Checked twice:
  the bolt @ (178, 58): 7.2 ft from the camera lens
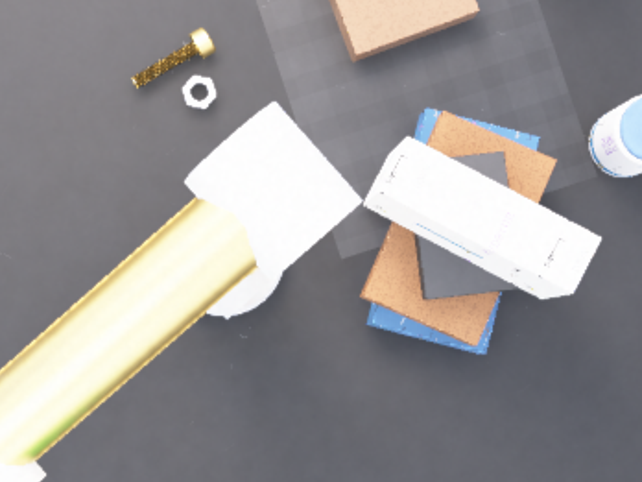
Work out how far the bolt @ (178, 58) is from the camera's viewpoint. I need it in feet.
7.2 ft.
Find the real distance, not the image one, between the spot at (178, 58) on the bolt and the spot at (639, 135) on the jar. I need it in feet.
1.7 ft.
